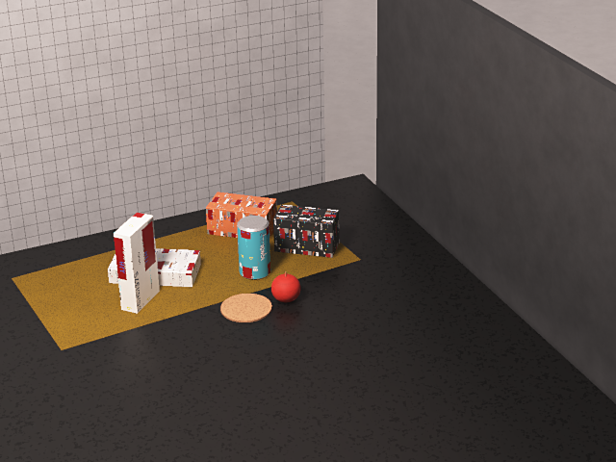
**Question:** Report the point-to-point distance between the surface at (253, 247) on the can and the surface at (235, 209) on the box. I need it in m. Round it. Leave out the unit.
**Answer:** 0.2

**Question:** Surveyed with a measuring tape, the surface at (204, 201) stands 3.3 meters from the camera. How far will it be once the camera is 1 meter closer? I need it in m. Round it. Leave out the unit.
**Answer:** 2.3

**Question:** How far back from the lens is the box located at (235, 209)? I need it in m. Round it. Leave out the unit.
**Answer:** 2.9

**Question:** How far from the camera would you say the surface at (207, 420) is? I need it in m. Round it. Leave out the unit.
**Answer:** 2.3

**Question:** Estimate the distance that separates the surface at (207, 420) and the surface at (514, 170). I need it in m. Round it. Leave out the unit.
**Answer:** 0.8

